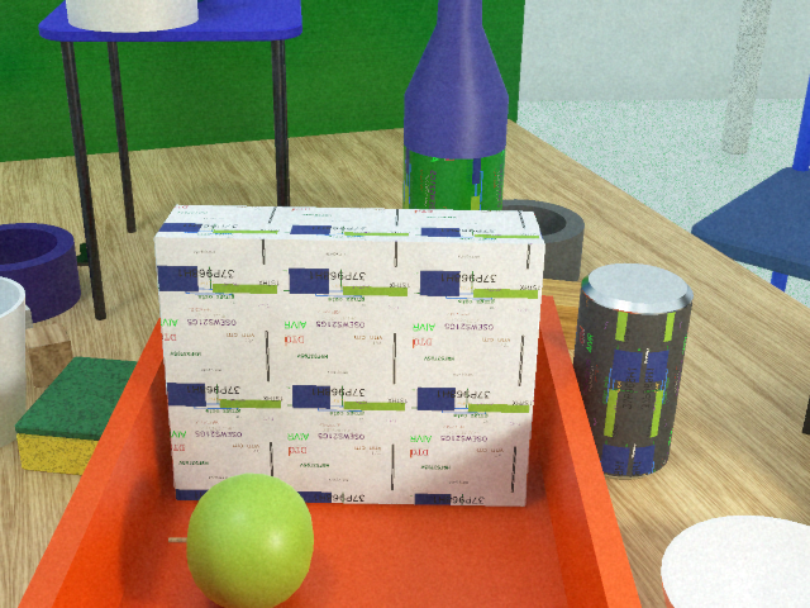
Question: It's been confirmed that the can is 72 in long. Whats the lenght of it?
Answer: Roughly 5.2 in. The 72 in figure must have the wrong number or unit.

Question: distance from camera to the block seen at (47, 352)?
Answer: Somewhere near 28.6 in.

